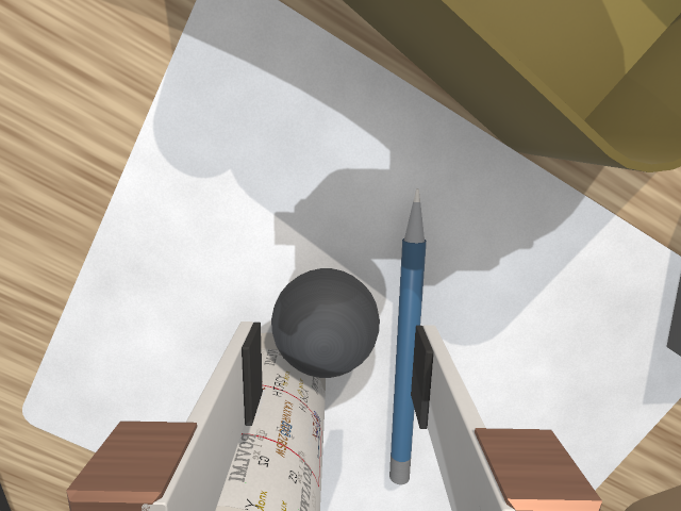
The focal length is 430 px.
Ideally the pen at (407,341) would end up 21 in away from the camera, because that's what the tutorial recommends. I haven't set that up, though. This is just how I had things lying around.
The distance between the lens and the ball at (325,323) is 6 in.
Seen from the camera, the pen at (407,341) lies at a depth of 7.4 in.
